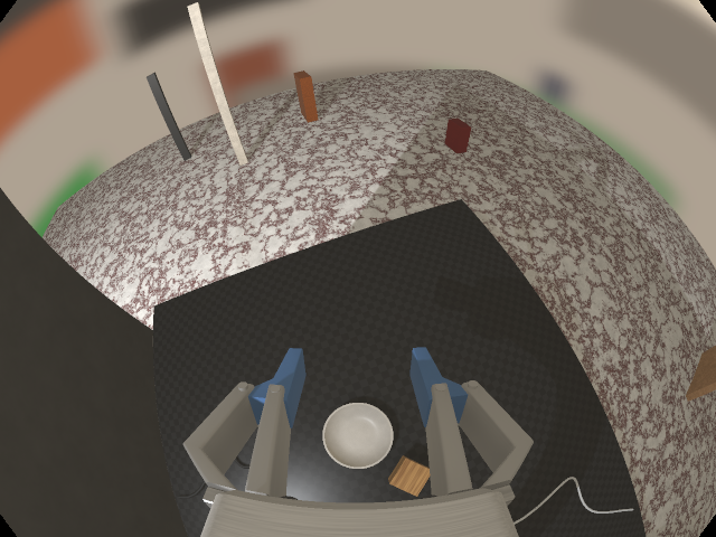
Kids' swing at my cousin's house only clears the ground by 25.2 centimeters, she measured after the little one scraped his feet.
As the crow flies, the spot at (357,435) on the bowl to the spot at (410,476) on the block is 10.3 centimeters.
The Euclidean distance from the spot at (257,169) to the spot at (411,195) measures 135.7 centimeters.
